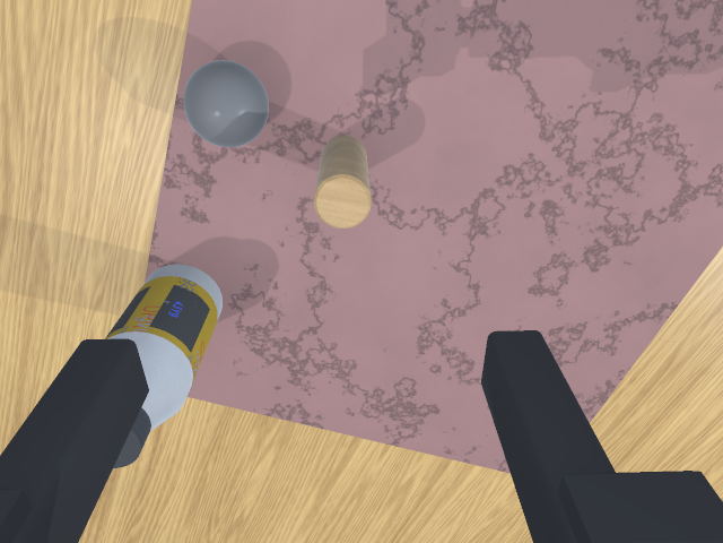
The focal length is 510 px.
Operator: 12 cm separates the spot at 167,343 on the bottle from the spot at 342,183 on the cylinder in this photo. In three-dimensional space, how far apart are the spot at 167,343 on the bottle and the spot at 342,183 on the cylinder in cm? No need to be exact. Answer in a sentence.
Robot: Measured in 3D, the distance from the spot at 167,343 on the bottle to the spot at 342,183 on the cylinder is 12 cm.
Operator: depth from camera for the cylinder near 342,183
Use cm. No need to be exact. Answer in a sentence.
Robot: Relative to the camera, the cylinder near 342,183 sits at a depth of 22 cm.
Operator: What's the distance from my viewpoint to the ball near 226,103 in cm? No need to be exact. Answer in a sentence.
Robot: Relative to the camera, the ball near 226,103 sits at a depth of 23 cm.
